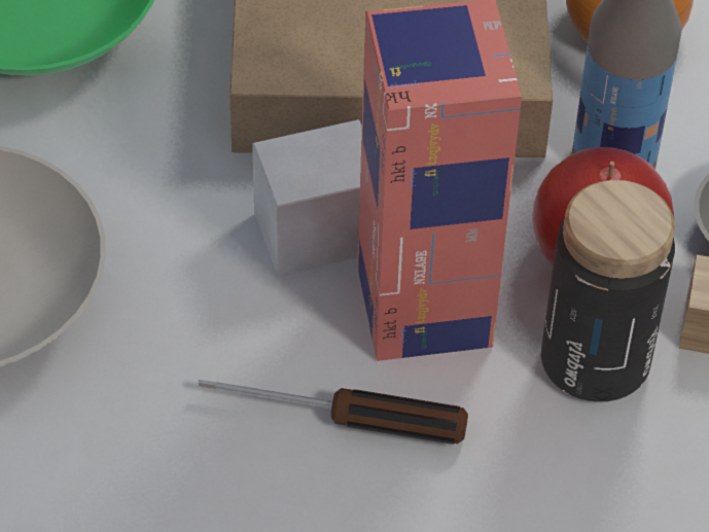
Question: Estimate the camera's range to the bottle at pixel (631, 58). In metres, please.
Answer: 1.29 meters

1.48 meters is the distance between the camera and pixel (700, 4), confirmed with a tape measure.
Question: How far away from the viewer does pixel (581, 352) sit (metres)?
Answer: 1.24 meters

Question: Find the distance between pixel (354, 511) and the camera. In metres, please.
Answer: 1.24 meters

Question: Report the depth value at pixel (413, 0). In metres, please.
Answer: 1.4 meters

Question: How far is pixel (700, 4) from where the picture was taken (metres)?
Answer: 1.48 meters

